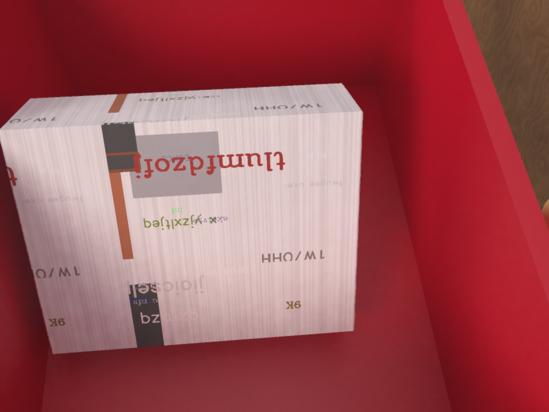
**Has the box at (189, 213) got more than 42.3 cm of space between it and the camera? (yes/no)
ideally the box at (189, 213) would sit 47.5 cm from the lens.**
no

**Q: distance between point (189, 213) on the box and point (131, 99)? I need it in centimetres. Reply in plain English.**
The straight-line distance between point (189, 213) on the box and point (131, 99) is 8.1 cm.

